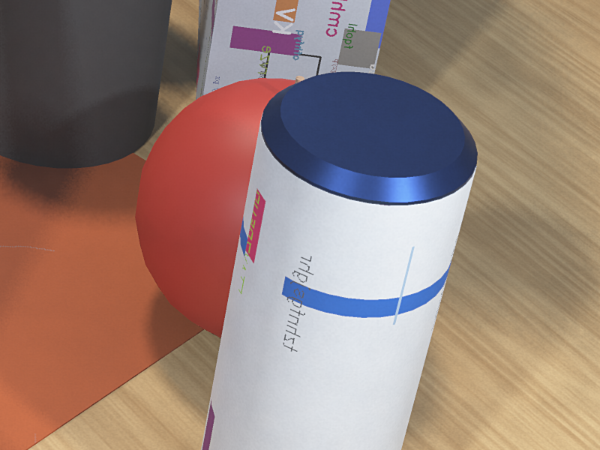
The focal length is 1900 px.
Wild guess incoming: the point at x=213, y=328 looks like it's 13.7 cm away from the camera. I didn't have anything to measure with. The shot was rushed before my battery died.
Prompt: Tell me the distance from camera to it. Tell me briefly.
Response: About 56.6 cm.

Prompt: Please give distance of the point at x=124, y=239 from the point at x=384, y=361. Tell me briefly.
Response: Somewhere around 17.5 cm.

